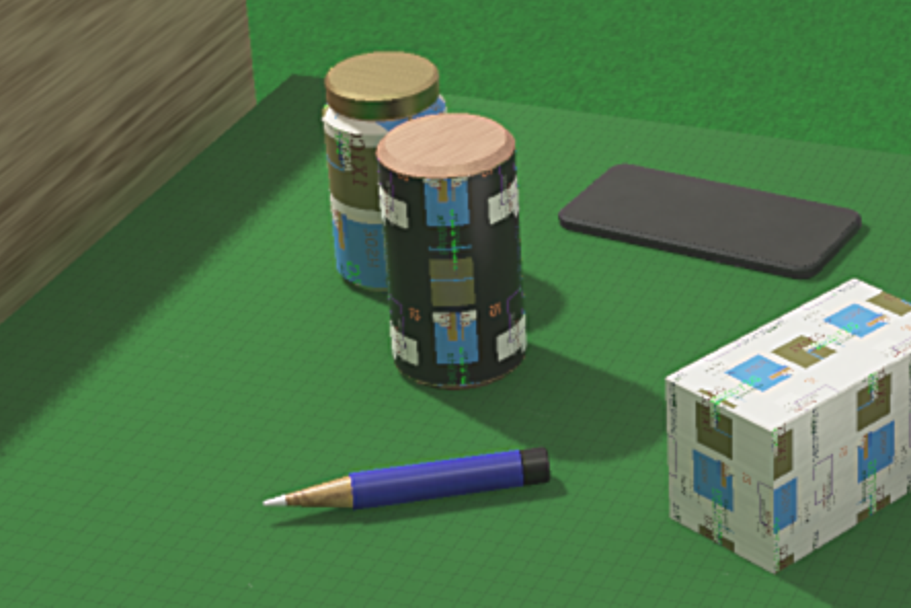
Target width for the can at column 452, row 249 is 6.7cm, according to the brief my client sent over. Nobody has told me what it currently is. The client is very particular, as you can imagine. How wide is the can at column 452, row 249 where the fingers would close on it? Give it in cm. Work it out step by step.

Distance ≈ 131.4 cm
Endpoints: (387, 255), (520, 247)
Apparent size = √((520 - 387)² + (255 - 247)²) = 133 px
Focal length ≈ 2730 px
Real size = distance × apparent size / focal length = 131.4 × 133 / 2730 = 6.4 cm
